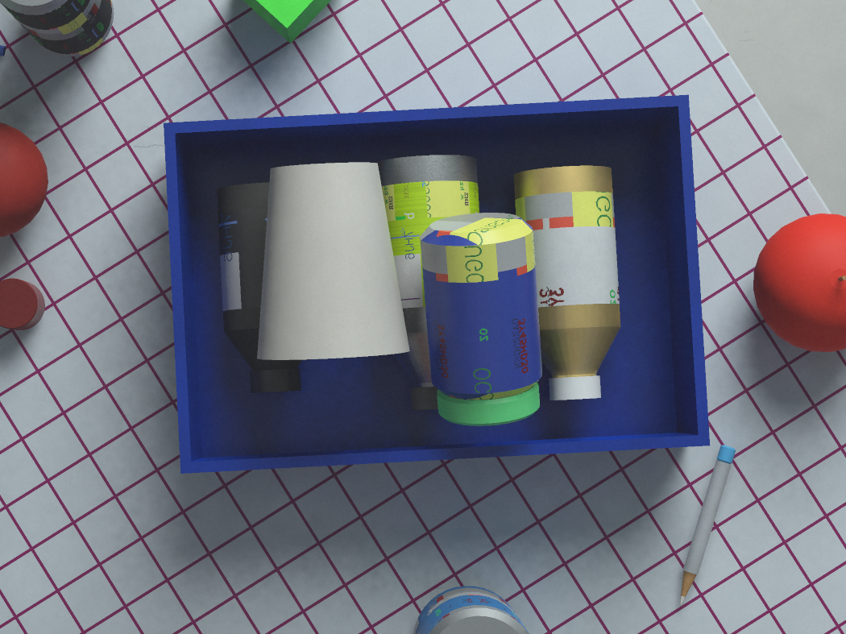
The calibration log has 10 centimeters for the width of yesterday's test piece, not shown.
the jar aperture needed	6 centimeters.
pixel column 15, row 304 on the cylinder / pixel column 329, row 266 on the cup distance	22 centimeters.
